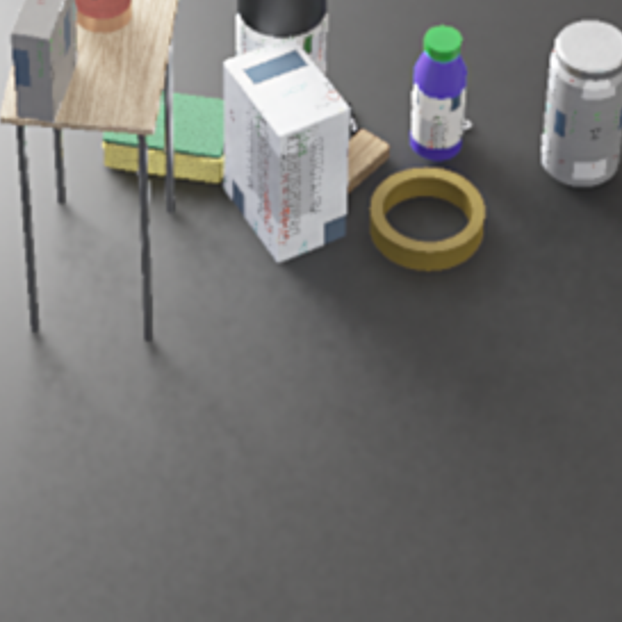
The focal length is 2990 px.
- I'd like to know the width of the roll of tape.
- 9 cm.
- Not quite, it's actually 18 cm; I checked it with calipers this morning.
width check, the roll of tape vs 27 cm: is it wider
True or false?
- False.
